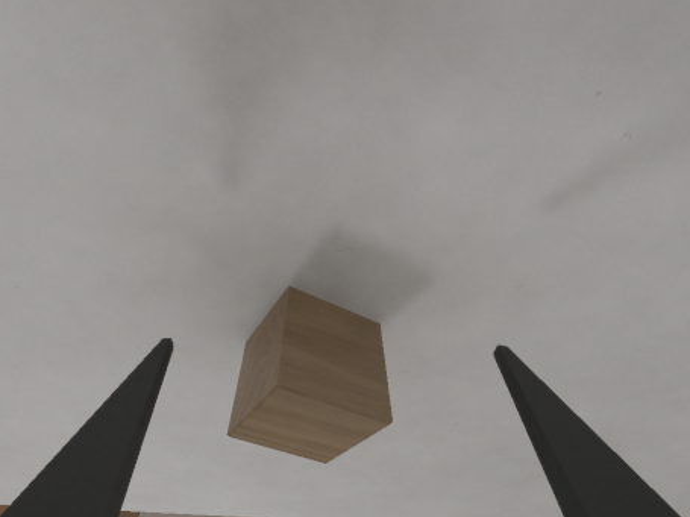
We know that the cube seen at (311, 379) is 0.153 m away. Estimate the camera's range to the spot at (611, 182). The depth of the spot at (611, 182) is 0.153 m.
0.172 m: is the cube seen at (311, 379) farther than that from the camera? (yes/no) no
